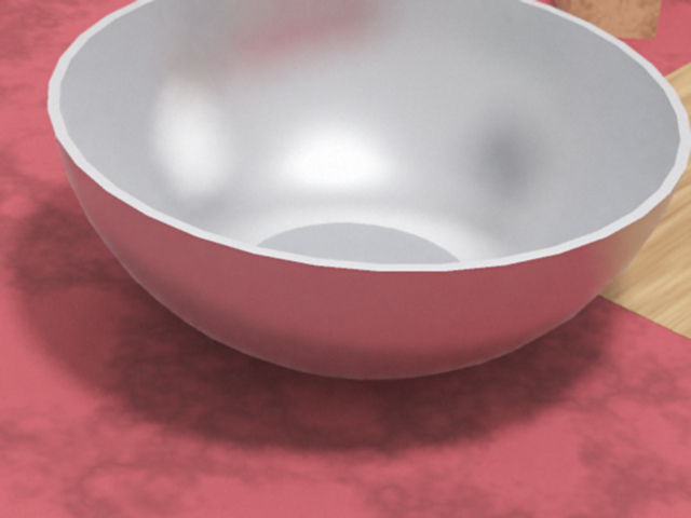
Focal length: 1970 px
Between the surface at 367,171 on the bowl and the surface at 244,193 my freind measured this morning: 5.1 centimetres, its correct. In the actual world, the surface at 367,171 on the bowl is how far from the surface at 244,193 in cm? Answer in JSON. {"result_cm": 5.1}
